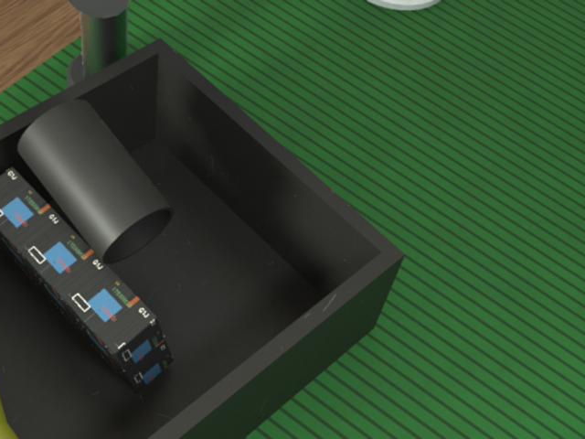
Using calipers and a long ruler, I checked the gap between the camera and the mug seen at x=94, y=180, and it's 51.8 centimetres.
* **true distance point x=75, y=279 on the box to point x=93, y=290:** 1.3 centimetres
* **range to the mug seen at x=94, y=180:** 51.8 centimetres
